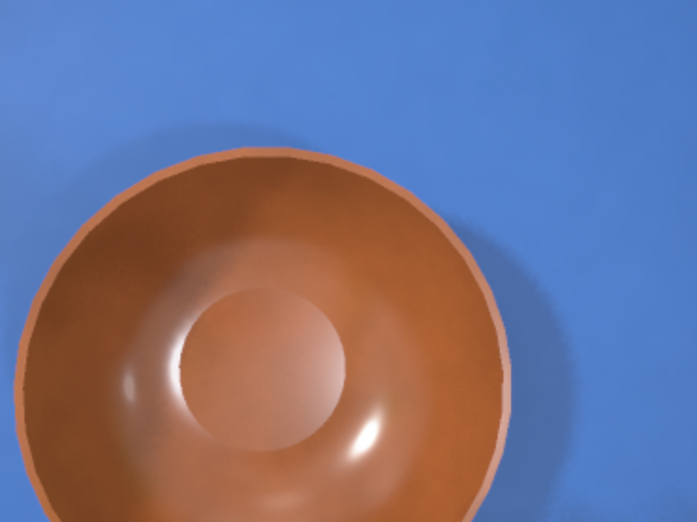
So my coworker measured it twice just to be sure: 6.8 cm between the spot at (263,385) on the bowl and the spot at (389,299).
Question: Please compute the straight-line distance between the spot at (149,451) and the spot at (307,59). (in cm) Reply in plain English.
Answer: 18.4 cm

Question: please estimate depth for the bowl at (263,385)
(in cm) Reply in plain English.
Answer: 31.2 cm from the camera.

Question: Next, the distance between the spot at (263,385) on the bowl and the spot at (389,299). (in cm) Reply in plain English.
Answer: 6.8 cm

